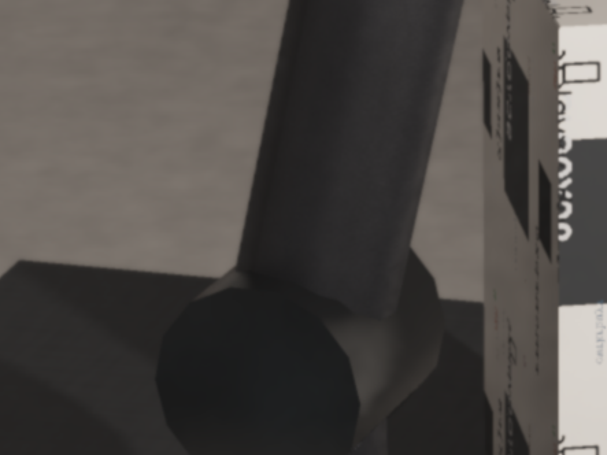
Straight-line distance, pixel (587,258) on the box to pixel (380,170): 0.12 meters.
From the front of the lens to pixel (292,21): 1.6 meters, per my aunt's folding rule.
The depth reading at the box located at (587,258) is 1.69 meters.
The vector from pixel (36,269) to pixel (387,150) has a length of 0.6 meters.
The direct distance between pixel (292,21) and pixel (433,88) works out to 0.06 meters.
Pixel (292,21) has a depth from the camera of 1.6 meters.
